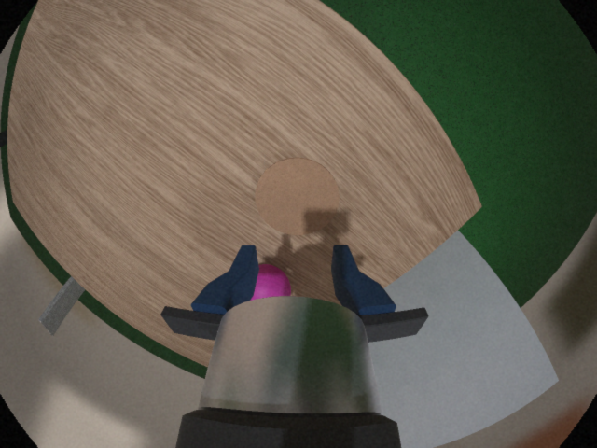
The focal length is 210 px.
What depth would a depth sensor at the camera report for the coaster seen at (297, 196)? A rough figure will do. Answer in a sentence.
The camera sees the coaster seen at (297, 196) at a depth of 9 in.

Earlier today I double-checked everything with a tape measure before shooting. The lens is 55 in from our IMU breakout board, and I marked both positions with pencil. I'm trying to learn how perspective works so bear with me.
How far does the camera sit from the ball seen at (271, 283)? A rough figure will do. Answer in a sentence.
The depth of the ball seen at (271, 283) is 9 in.

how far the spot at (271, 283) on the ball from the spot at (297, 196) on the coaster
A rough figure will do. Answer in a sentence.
The straight-line distance between the spot at (271, 283) on the ball and the spot at (297, 196) on the coaster is 4 in.

